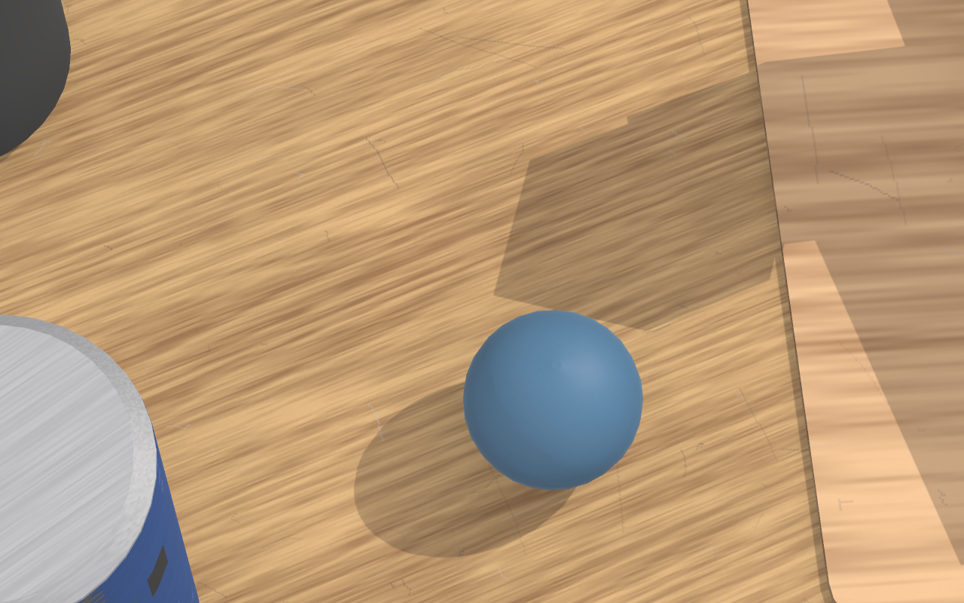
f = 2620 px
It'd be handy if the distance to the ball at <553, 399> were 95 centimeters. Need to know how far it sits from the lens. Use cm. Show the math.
Physical size ≈ 4.2 cm
Edge pixels: (489, 336), (616, 463)
Size in the image = √((616 - 489)² + (463 - 336)²) = 180 px
Distance from the camera = focal length · physical size / size in the image = 2620 · 4.2 / 180 = 61.1 cm
